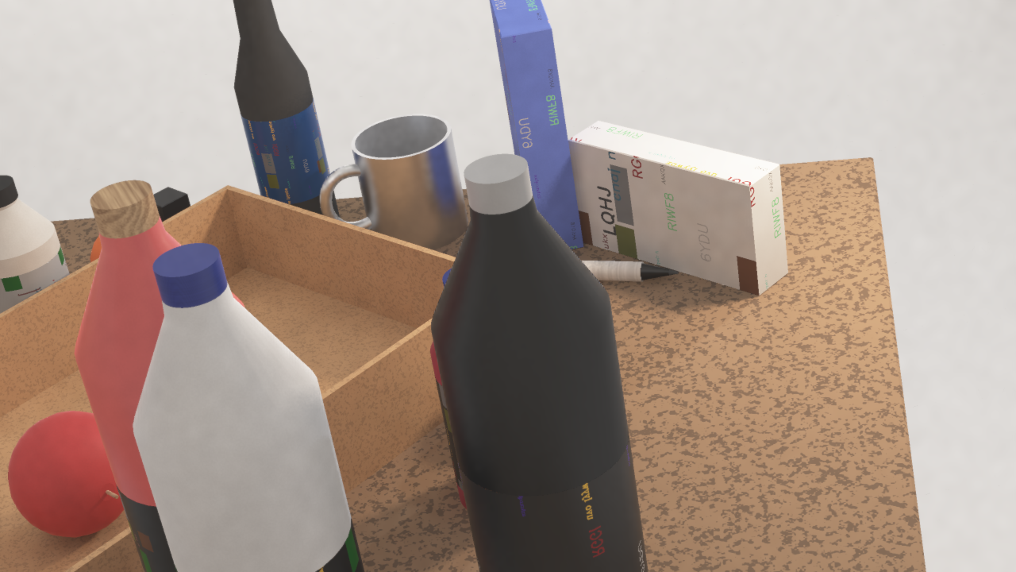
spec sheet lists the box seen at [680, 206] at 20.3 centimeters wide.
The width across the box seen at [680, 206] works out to 20.3 centimeters.
